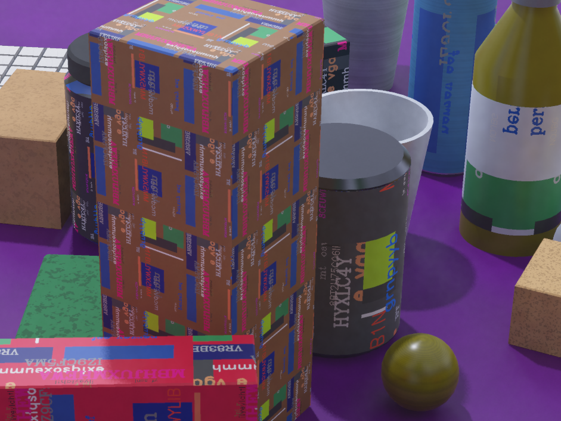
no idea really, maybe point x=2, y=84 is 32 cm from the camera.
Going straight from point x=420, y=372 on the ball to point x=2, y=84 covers 46.2 cm.
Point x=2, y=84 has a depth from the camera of 104.8 cm.
